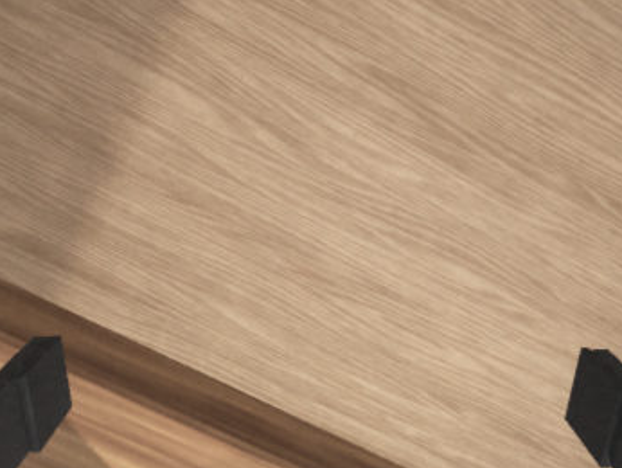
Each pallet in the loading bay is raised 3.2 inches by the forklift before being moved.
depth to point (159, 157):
41.9 inches
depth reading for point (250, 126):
41.1 inches
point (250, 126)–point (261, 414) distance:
35.9 inches
